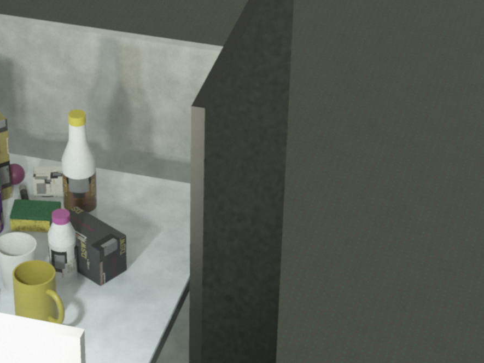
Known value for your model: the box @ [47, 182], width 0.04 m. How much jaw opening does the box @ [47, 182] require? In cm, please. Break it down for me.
Physical size ≈ 4.0 cm (from the question)
There's nothing to calculate: the width is 4.0 cm.
